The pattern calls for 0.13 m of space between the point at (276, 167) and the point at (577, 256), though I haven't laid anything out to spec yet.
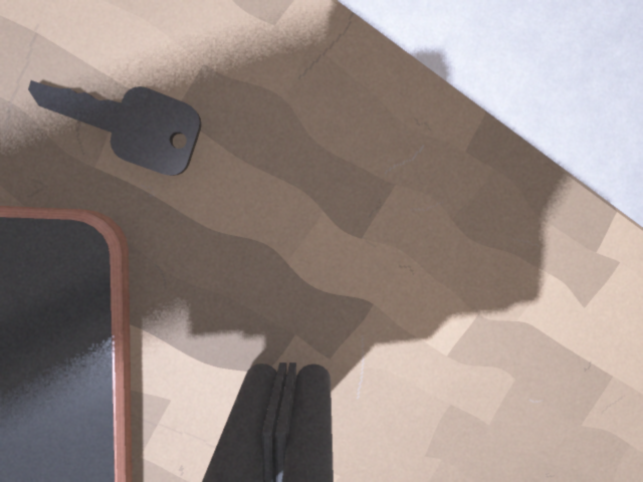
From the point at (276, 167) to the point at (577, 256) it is 0.098 m.
